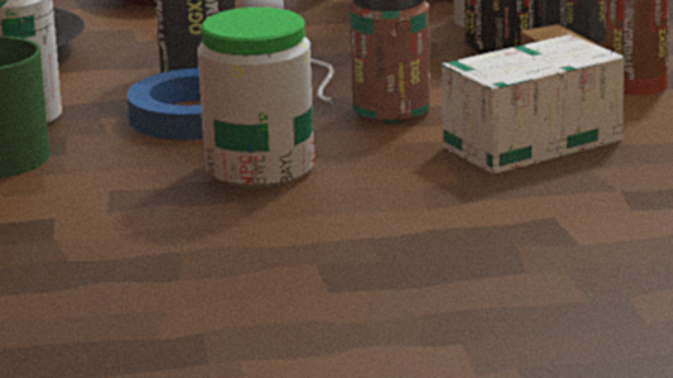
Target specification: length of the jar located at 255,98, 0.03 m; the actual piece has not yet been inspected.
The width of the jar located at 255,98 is 0.09 m.
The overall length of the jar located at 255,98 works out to 0.14 m.
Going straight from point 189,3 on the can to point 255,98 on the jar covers 0.25 m.
